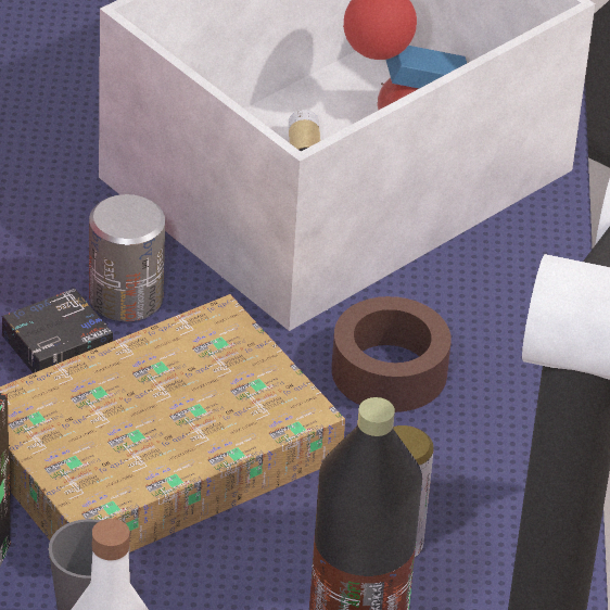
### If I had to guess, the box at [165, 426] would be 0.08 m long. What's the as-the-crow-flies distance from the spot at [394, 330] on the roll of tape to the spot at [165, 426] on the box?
0.29 m.

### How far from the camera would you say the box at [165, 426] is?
3.01 m.

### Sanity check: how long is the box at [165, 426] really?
0.3 m.

